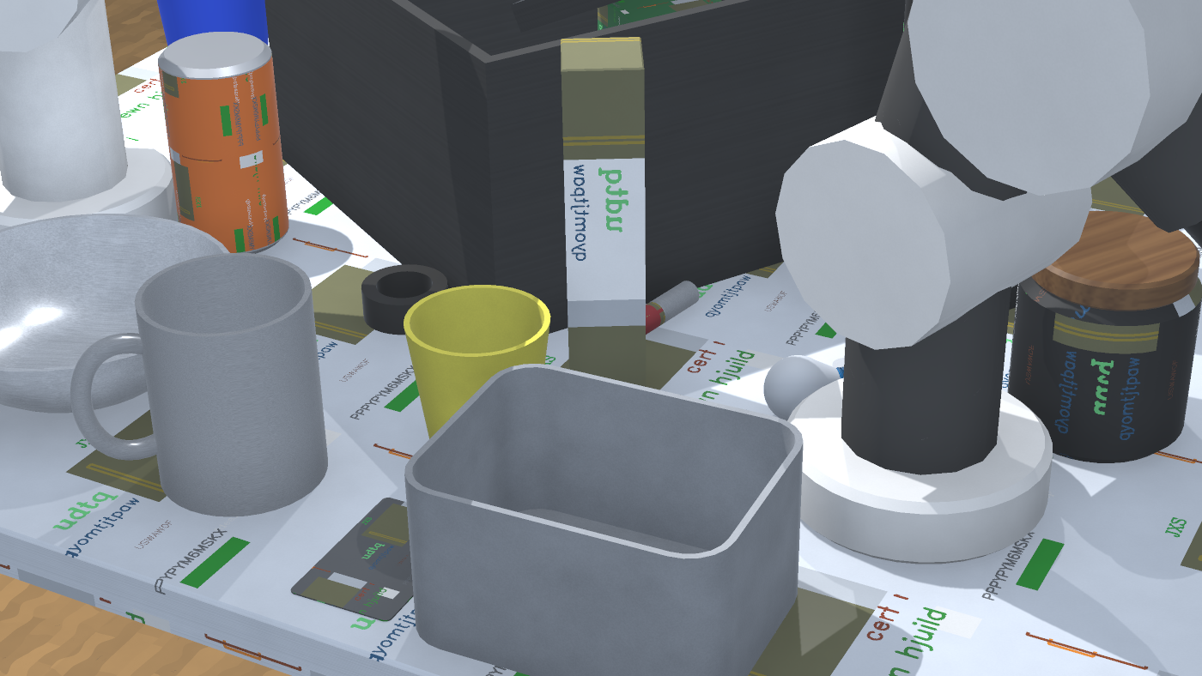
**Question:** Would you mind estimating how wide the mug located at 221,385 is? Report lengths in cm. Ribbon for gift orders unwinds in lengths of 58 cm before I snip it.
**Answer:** I'd say 12 cm.

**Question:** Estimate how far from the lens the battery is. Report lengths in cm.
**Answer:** The camera is 118 cm from the battery.

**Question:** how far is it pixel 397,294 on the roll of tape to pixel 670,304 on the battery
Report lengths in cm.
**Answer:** Looks like 16 cm.

